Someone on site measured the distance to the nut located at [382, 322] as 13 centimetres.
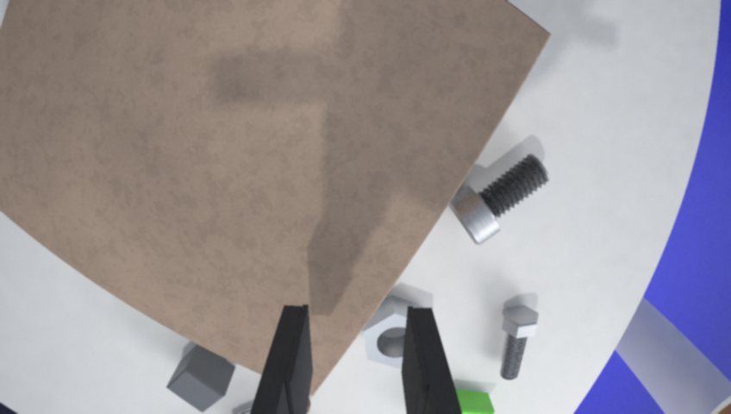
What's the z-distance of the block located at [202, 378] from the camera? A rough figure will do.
It's 13 centimetres away.

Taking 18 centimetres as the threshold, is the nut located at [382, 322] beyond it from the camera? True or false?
false

